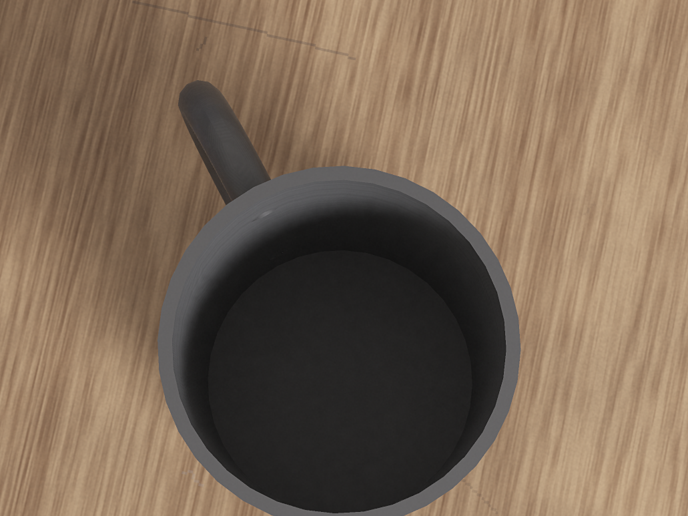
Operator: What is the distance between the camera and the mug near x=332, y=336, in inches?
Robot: I'd estimate 20.1 inches.
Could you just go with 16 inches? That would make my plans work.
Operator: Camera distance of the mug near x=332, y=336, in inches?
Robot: Roughly 20.1 inches from the viewpoint.
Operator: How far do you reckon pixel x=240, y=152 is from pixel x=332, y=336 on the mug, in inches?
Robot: About 3.9 inches.
